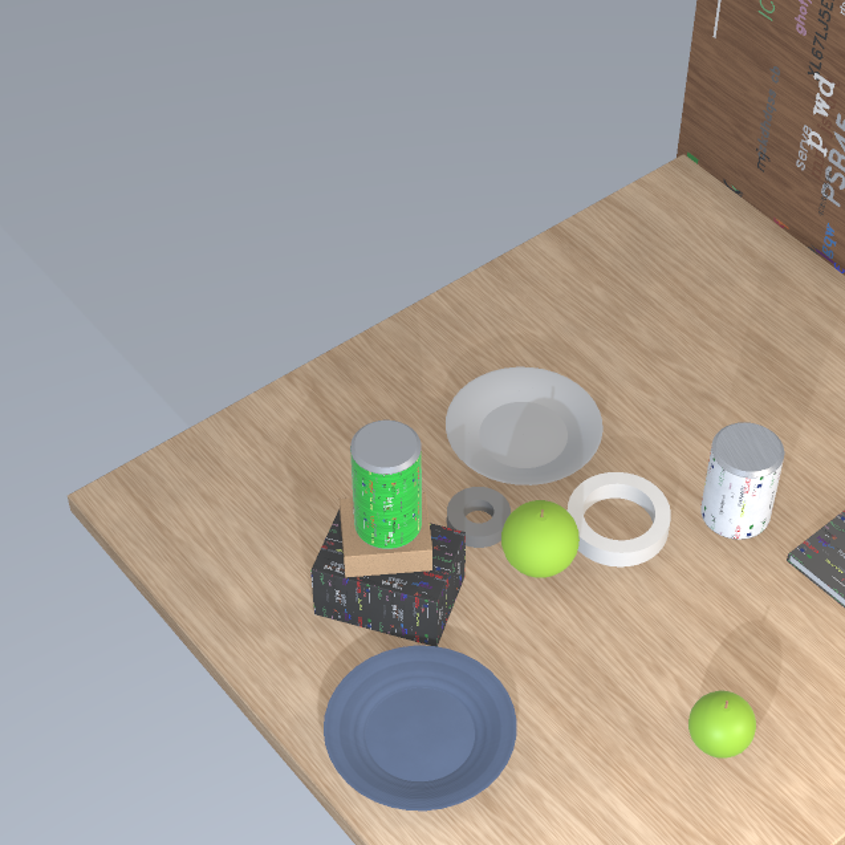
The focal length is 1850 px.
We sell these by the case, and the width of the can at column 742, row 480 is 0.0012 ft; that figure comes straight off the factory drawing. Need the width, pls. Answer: It looks closer to 0.2 ft, so I'd double-check that 0.0012 ft.
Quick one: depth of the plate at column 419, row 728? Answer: 5.9 ft
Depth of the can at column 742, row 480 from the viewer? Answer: 6.1 ft
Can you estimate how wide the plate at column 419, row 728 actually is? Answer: 0.6 ft
